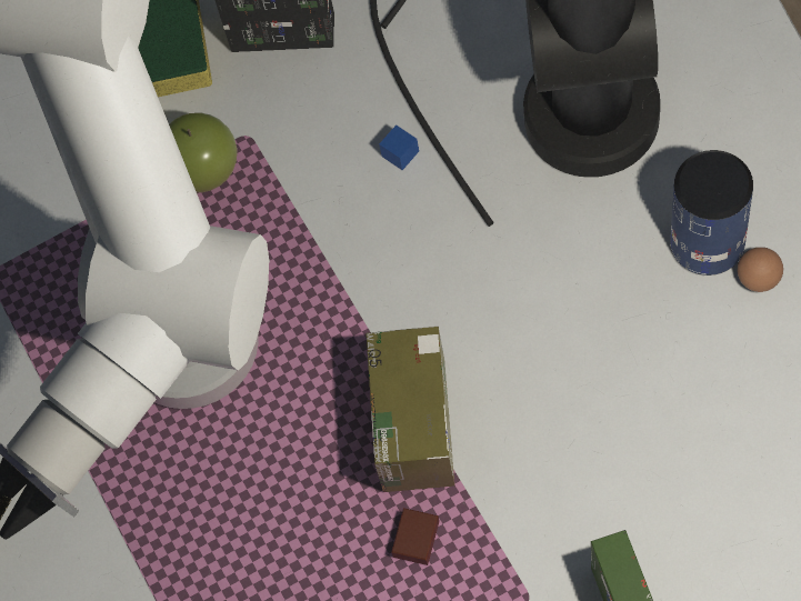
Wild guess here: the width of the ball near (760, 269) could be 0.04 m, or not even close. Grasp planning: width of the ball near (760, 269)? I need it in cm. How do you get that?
Depth: about 183.5 cm
Endpoints: (738, 269), (782, 269)
Size in pixels = 782 - 738 = 44 px
Focal length: about 2100 px
Actual size = depth * size in pixels / focal length = 183.5 * 44 / 2100 = 3.8 cm
